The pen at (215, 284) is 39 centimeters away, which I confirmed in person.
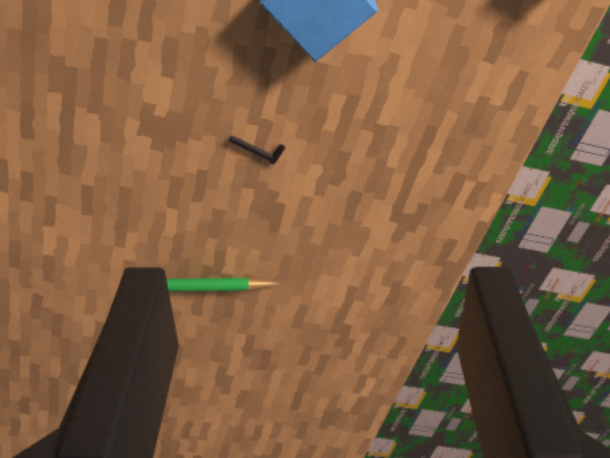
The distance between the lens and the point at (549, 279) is 147.5 centimeters.
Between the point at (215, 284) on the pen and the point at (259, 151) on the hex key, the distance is 10 centimeters.
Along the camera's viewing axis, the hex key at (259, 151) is 33.4 centimeters out.
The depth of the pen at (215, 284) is 39 centimeters.
